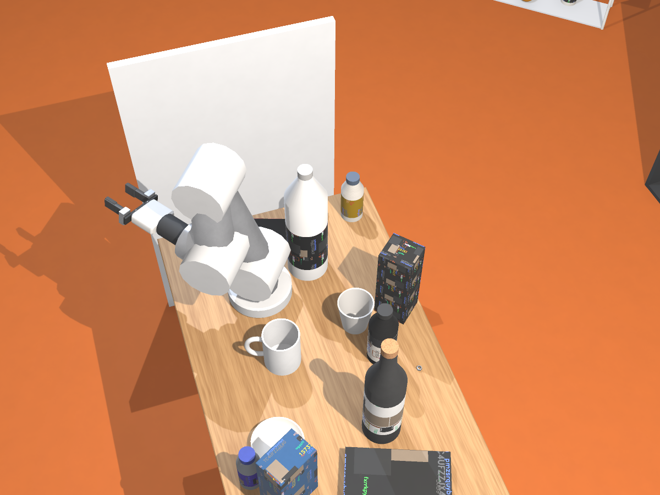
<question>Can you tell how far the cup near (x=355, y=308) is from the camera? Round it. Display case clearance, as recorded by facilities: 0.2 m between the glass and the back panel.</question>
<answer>approximately 1.9 m</answer>
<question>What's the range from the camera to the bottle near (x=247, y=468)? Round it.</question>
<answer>approximately 1.6 m</answer>
